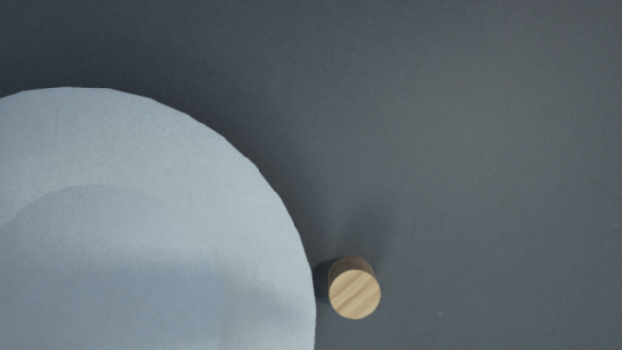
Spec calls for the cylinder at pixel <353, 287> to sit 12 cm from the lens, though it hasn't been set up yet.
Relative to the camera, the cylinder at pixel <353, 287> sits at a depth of 23 cm.
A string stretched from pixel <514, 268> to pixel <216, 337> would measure 16 cm.
